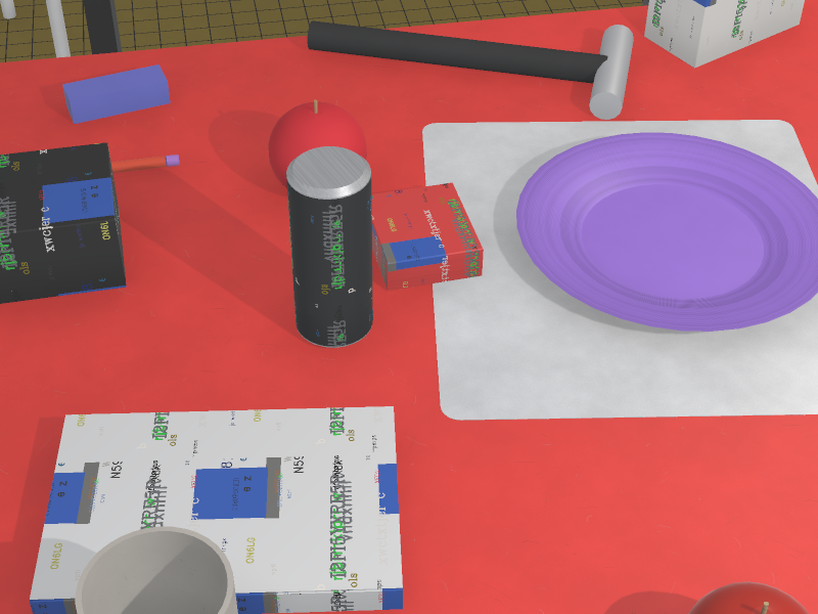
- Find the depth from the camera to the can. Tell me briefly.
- It's about 855 mm away.
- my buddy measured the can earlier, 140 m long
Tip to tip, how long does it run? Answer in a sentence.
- About 138 mm, going by the photo. Is 140 m a typo?
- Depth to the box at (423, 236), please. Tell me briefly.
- Close to 968 mm.
